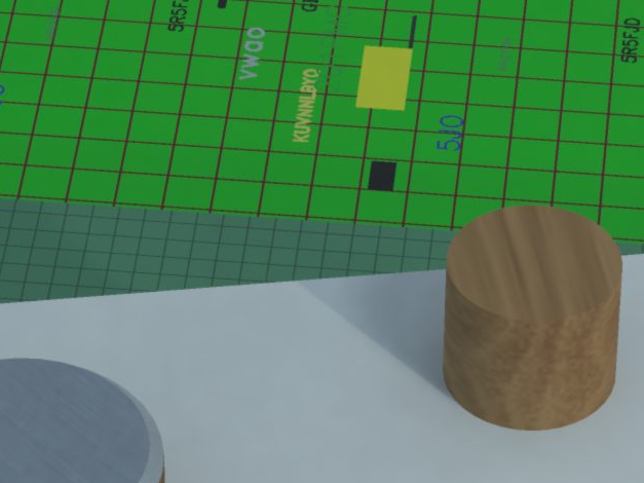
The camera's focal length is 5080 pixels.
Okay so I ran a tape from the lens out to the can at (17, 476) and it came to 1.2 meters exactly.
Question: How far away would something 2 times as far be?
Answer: 2.4 meters

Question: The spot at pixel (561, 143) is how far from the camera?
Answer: 2.57 meters

